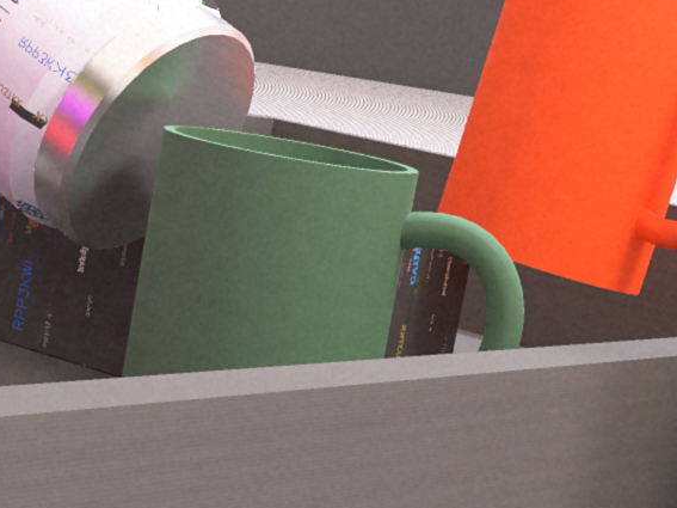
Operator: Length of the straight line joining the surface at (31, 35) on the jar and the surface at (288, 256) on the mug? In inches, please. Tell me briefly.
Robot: Around 4.1 in.
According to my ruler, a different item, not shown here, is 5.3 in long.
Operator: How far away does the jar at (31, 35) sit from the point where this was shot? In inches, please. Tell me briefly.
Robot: Its depth is about 21.9 in.
